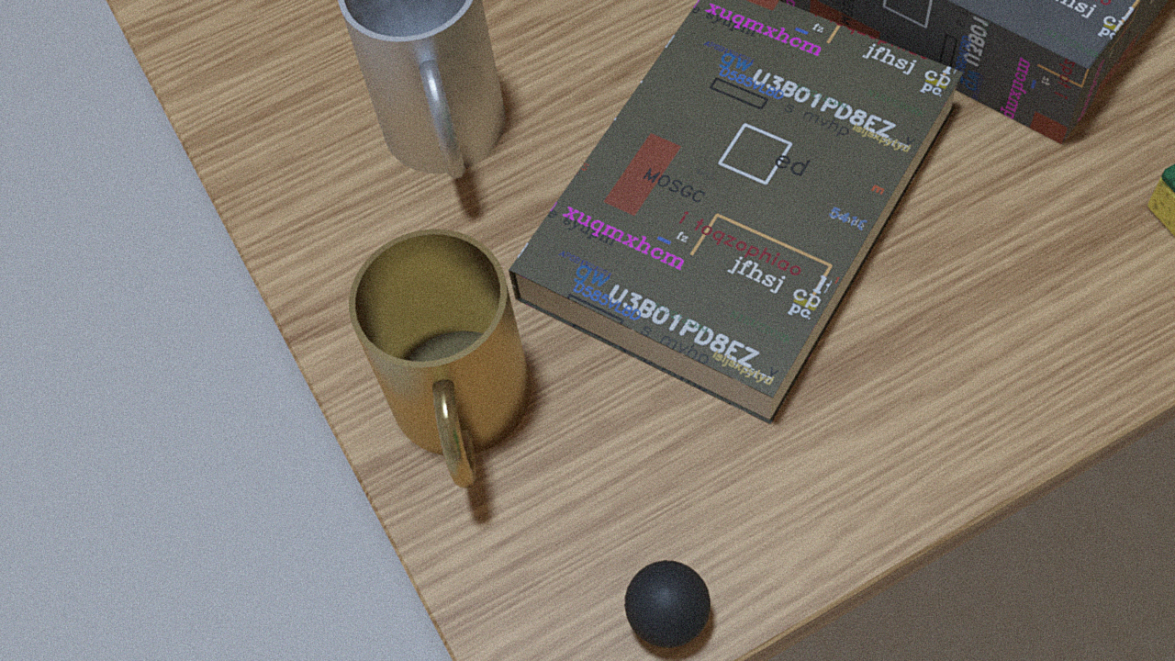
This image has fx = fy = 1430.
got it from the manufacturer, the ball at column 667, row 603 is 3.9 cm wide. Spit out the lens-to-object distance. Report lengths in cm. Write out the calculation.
True size = 3.9 cm (given)
Endpoints: (629, 584), (706, 623)
Size in pixels = sqrt((706 - 629)**2 + (623 - 584)**2) = 86 px
Depth = focal length * true size / size in pixels = 1430 * 3.9 / 86 = 64.8 cm
